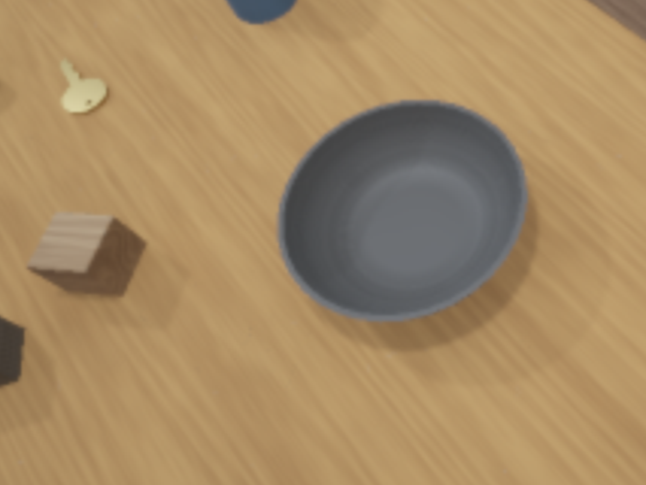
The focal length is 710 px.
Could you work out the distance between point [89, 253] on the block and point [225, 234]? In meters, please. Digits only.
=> 0.063
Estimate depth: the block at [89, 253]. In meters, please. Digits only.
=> 0.408
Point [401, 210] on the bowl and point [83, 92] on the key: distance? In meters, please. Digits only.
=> 0.232
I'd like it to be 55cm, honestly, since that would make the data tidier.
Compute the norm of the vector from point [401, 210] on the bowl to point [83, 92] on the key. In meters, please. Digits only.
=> 0.232
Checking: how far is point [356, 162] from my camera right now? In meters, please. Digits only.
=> 0.401
